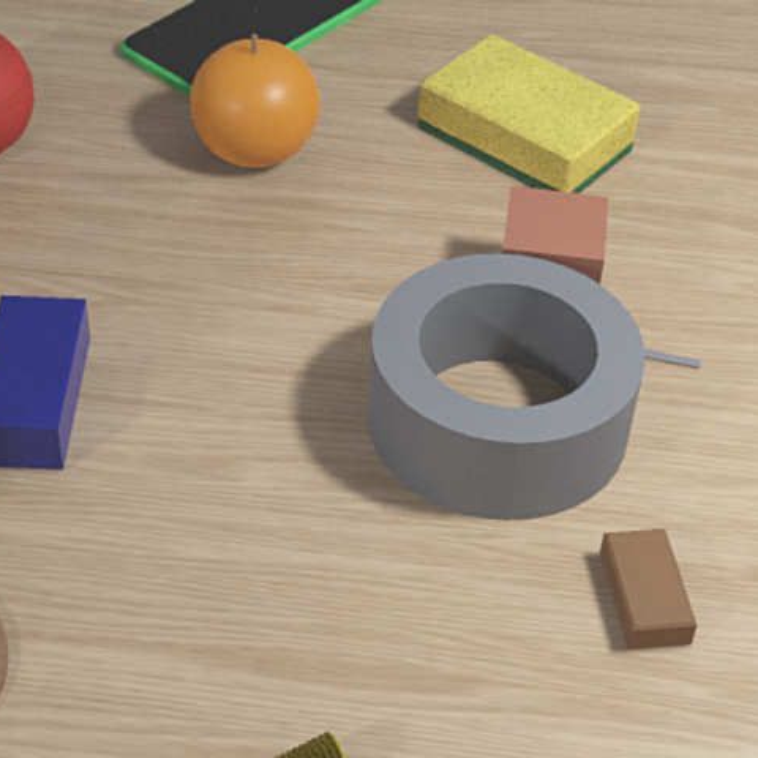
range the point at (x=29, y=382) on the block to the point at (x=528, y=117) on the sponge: 301 mm
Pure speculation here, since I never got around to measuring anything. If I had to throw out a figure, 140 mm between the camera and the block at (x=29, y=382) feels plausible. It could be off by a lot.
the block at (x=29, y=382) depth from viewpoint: 702 mm
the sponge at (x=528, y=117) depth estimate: 841 mm
